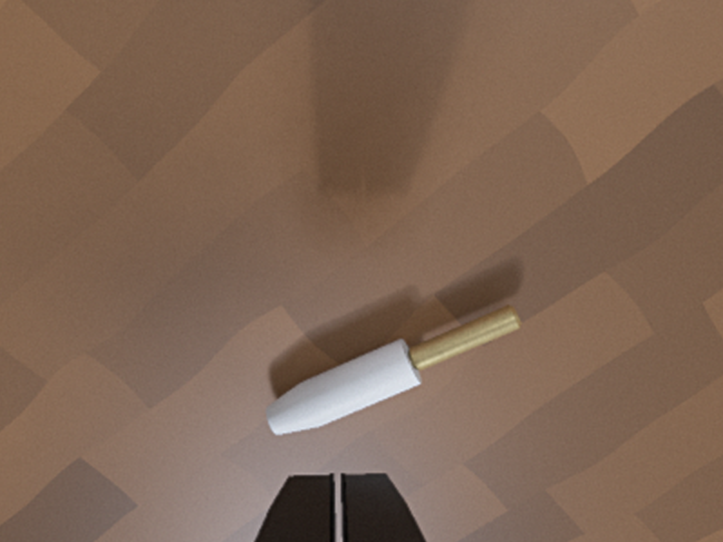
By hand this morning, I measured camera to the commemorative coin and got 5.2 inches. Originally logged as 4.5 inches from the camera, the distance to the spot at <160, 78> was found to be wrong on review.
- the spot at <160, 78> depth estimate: 3.8 inches
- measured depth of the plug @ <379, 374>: 4.3 inches
